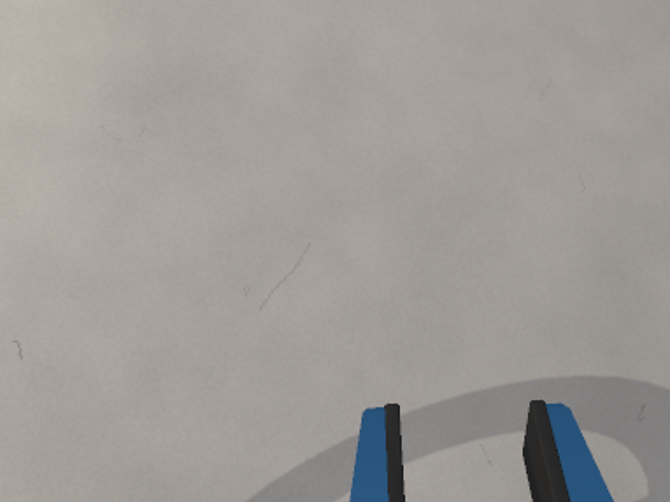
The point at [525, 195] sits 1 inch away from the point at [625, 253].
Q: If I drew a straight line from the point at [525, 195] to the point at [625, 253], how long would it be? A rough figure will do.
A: 1 inch
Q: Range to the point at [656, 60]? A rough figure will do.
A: 7 inches
